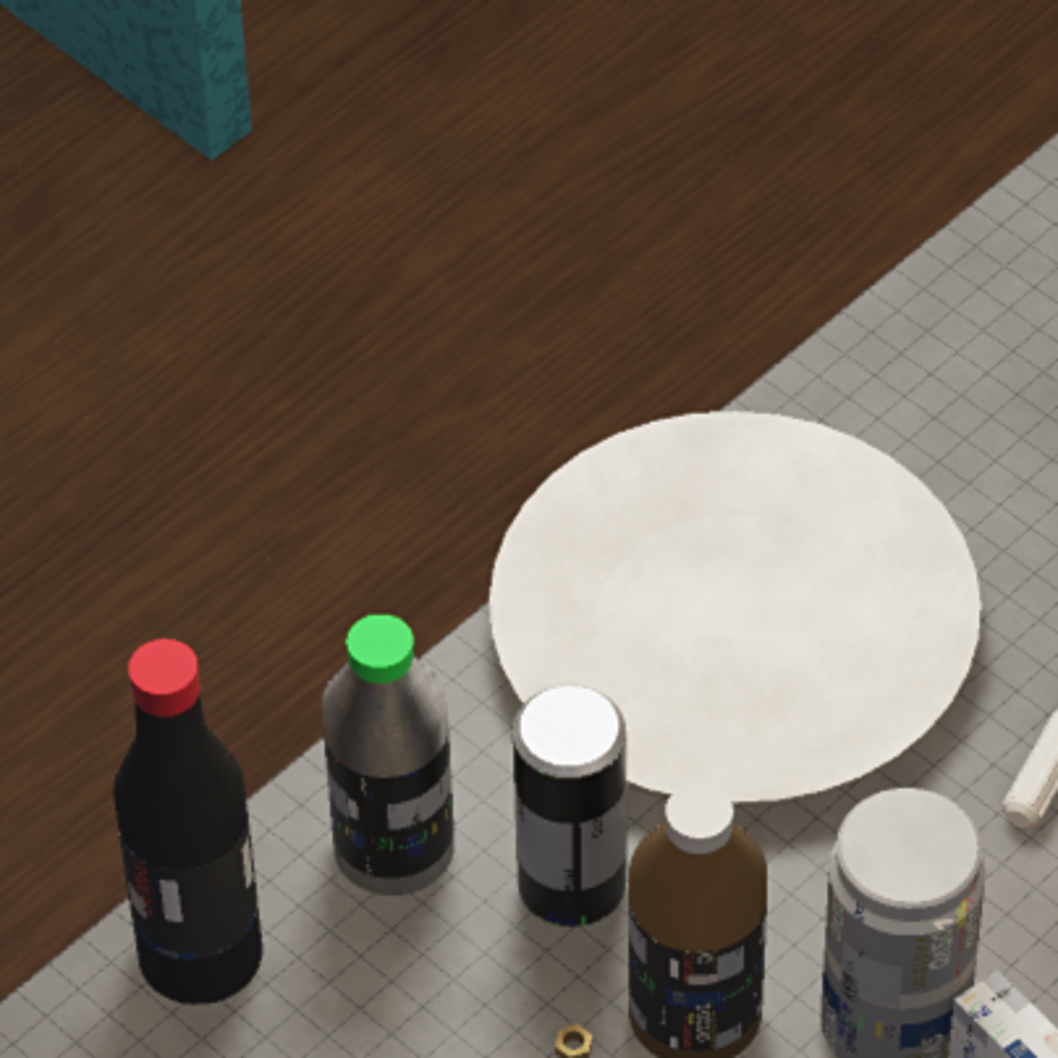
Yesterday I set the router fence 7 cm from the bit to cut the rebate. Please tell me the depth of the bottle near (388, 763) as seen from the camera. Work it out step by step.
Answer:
True span ≈ 5.8 cm
Endpoints: (325, 759), (448, 751)
Apparent span = sqrt((448 - 325)^2 + (759 - 751)^2) = 123 px
Focal length ≈ 4800 px
Distance = focal length * true span / apparent span = 4800 * 5.8 / 123 = 226.3 cm
